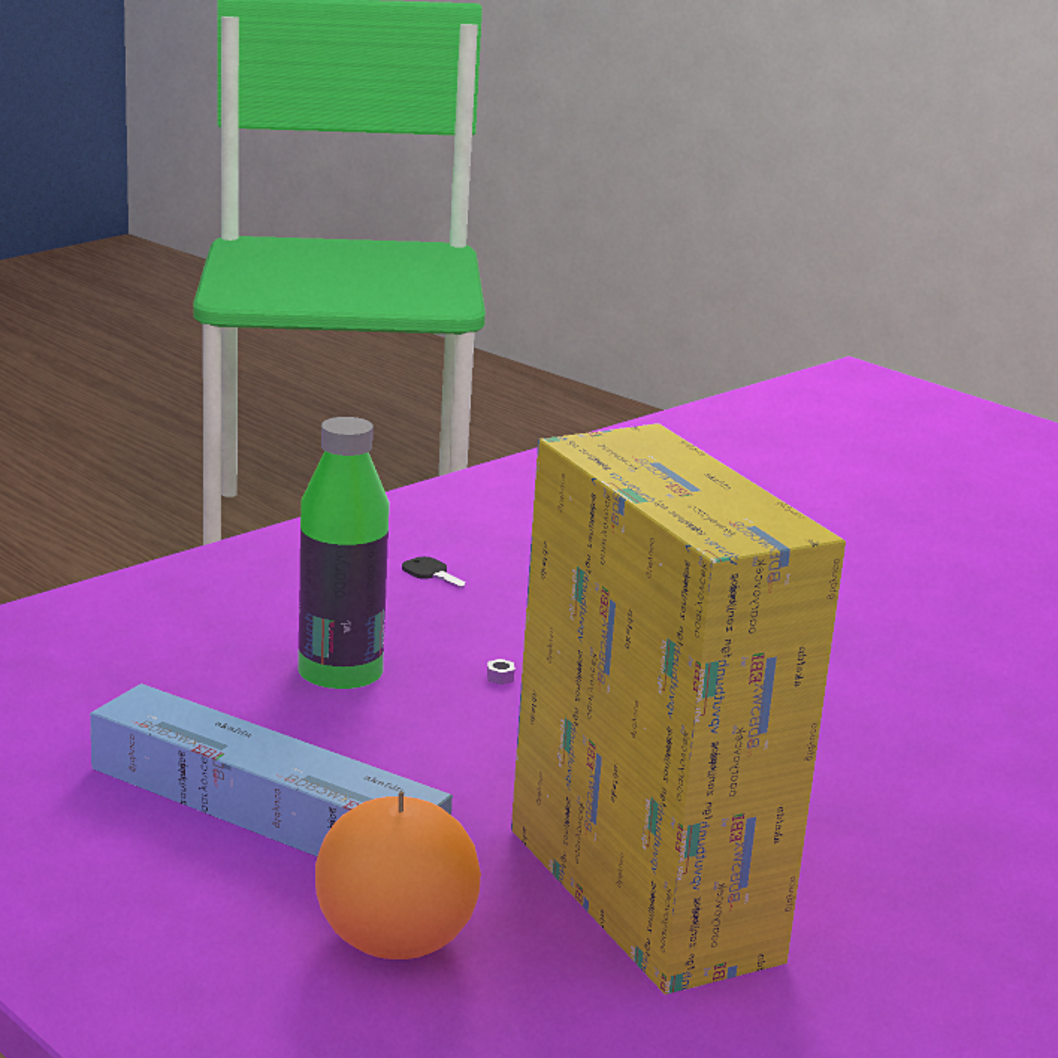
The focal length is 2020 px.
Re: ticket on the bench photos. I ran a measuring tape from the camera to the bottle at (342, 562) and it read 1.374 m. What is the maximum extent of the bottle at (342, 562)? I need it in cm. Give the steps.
Depth = 137.4 cm (from the question)
Edge pixels: (341, 688), (347, 417)
Size in the image = √((347 - 341)² + (688 - 417)²) = 271 px
Actual size = depth × size in the image / focal length = 137.4 × 271 / 2020 = 18.4 cm
